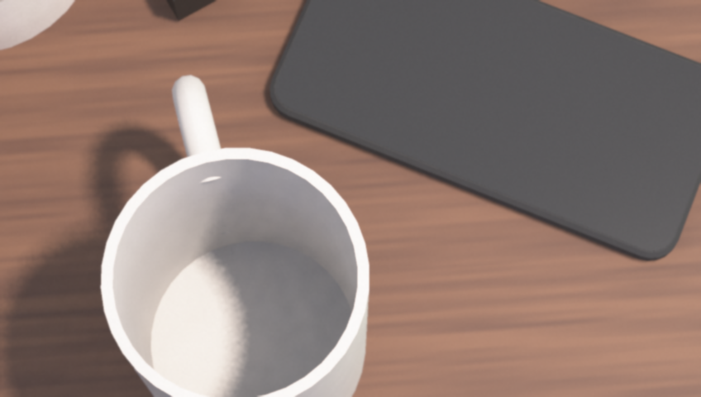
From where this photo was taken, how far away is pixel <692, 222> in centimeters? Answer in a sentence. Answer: It's about 61.9 cm away.
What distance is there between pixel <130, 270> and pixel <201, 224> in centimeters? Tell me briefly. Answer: roughly 4.4 cm
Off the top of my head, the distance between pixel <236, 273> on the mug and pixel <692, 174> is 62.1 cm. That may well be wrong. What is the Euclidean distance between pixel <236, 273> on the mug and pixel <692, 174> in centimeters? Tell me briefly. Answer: Looks like 15.5 cm.
